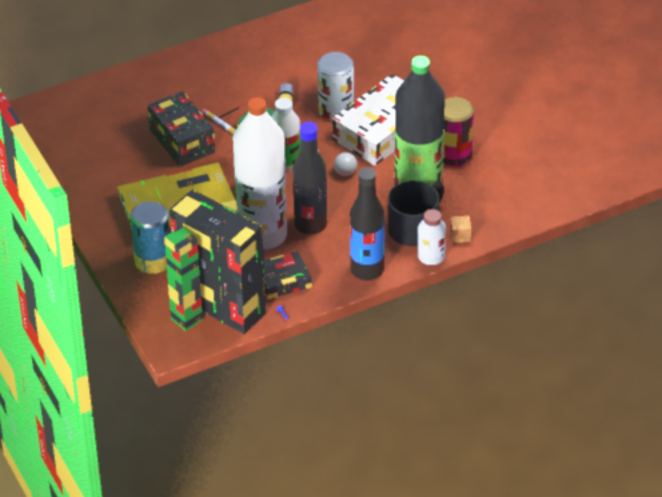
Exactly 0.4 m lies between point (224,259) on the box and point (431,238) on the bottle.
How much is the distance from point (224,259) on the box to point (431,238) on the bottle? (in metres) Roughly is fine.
0.4
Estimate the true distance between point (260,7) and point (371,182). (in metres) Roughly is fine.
1.8
